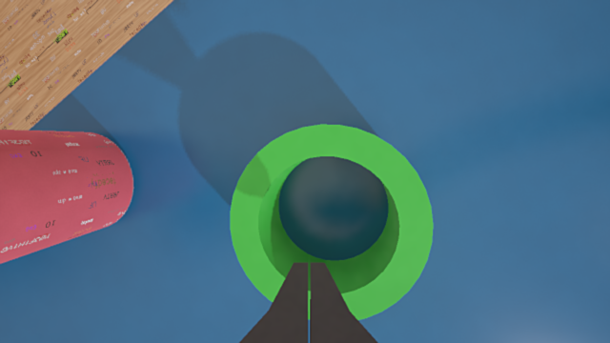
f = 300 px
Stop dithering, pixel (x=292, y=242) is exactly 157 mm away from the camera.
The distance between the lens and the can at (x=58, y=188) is 123 mm.
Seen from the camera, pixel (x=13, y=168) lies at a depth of 109 mm.
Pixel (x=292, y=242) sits 157 mm from the camera.
